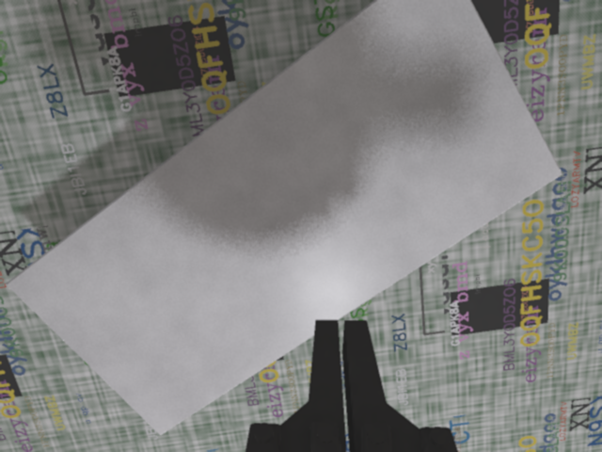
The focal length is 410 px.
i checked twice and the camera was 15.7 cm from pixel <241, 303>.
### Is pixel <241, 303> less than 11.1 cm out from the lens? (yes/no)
No.

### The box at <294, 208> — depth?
14.7 cm from the camera.

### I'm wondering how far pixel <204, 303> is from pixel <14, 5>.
13.8 cm

